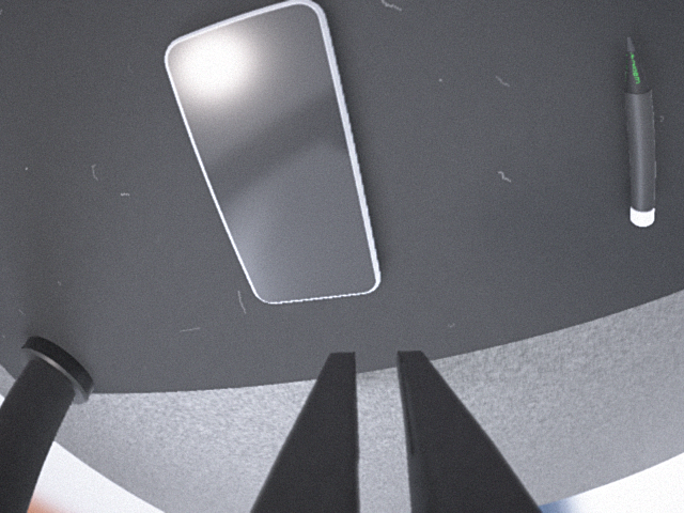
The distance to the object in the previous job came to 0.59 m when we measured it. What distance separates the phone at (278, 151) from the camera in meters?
0.153 m
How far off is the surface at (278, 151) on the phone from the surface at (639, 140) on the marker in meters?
0.168 m
